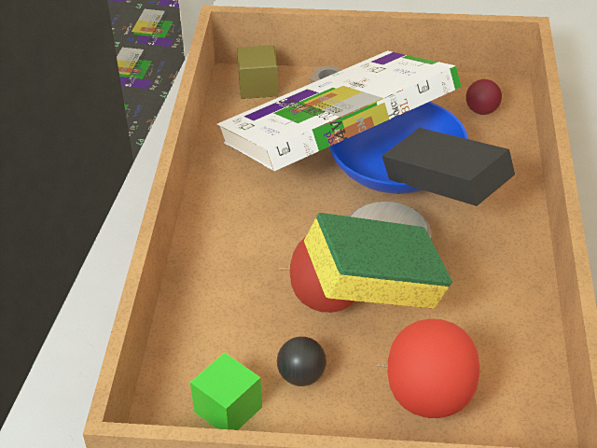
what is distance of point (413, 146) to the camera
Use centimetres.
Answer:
102.7
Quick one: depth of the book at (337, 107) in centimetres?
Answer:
104.9
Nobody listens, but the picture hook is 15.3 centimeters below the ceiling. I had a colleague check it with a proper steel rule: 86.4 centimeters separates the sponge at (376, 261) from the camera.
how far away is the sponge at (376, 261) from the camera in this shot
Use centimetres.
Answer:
86.4
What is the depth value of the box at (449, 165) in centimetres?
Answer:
97.6
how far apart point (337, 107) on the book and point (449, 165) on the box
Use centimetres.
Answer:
14
